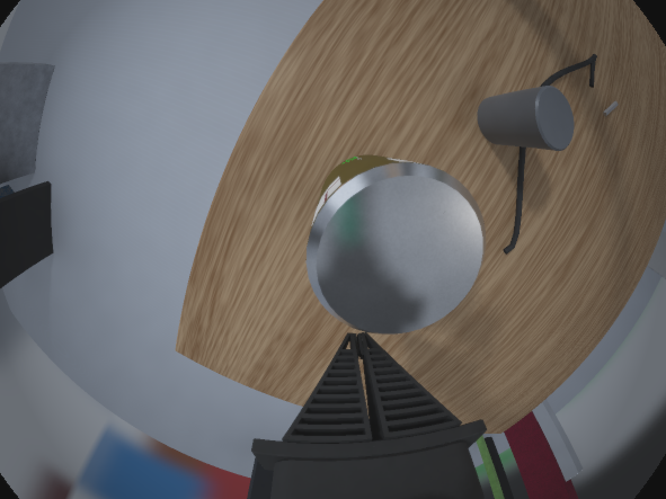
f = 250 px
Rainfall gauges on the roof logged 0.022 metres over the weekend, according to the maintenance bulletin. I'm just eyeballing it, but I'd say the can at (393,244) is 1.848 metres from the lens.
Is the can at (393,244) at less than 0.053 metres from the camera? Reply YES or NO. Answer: NO
